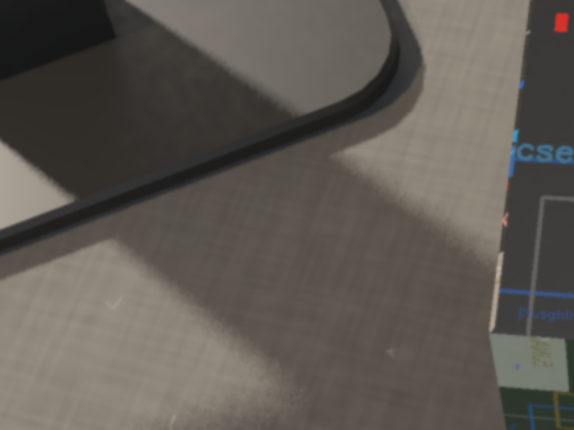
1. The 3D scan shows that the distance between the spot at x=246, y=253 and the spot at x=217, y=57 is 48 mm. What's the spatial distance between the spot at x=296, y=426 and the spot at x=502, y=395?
Around 121 mm
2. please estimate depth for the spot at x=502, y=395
Around 194 mm
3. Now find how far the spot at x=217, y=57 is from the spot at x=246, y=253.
48 mm
